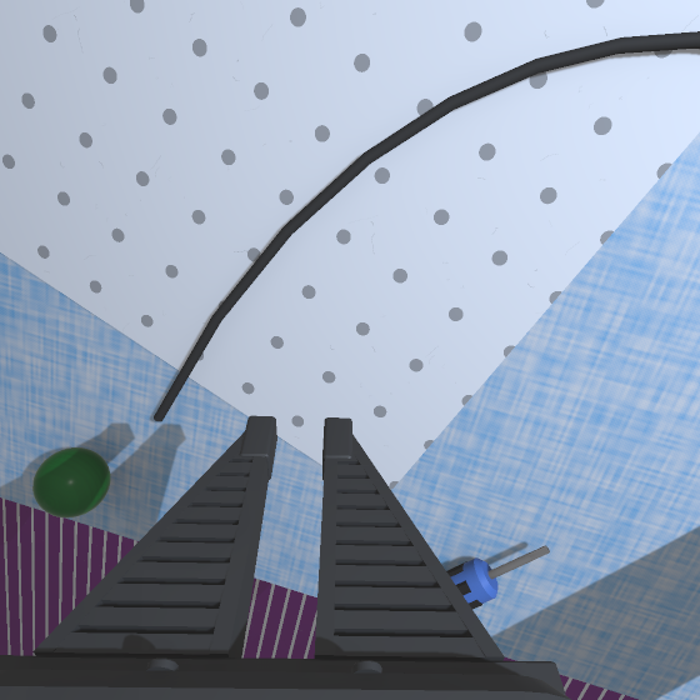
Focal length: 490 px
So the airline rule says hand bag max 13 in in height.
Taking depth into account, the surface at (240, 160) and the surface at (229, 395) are 5 in apart.
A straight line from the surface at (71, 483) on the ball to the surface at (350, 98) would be 10 in long.
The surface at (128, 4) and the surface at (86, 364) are 7 in apart.
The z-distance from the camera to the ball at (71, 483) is 11 in.
